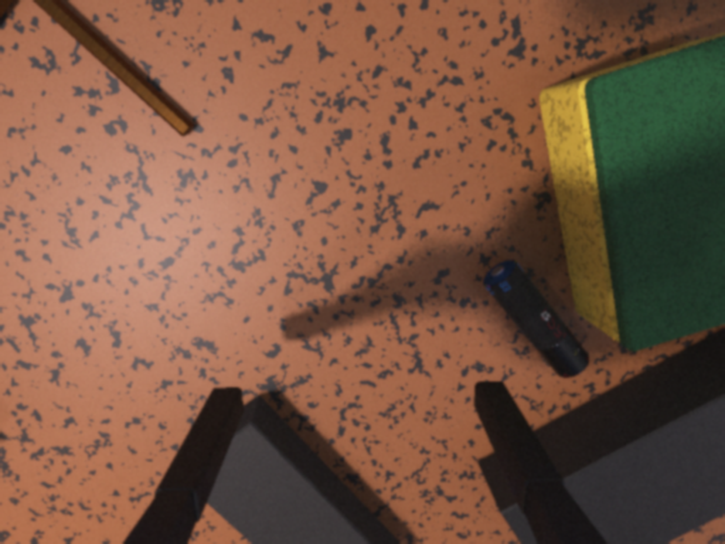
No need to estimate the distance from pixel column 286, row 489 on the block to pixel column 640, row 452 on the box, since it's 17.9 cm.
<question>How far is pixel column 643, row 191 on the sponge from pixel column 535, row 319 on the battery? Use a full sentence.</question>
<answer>The Euclidean distance from pixel column 643, row 191 on the sponge to pixel column 535, row 319 on the battery measures 7.4 cm.</answer>
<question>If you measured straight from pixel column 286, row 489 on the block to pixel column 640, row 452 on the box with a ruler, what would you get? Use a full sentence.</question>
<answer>The 3D distance between pixel column 286, row 489 on the block and pixel column 640, row 452 on the box comes to 17.9 cm.</answer>
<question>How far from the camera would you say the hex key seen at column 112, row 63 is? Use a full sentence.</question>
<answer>The hex key seen at column 112, row 63 sits 18.5 cm from the camera.</answer>
